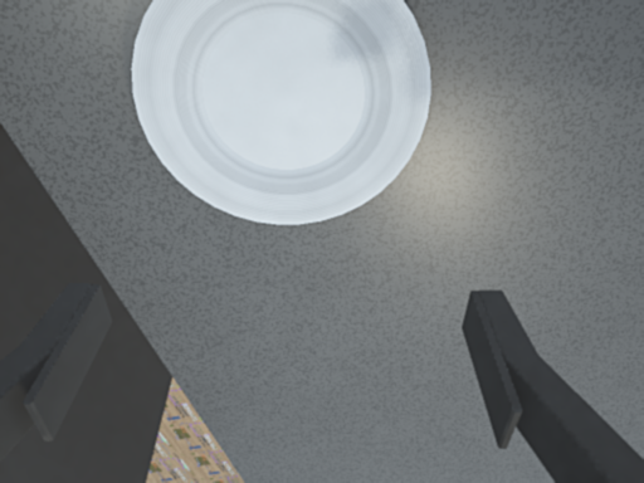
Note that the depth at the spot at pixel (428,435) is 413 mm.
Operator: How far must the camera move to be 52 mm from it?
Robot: 361 mm.
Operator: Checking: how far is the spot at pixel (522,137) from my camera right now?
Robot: Around 244 mm.
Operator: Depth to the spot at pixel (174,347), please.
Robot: Around 335 mm.
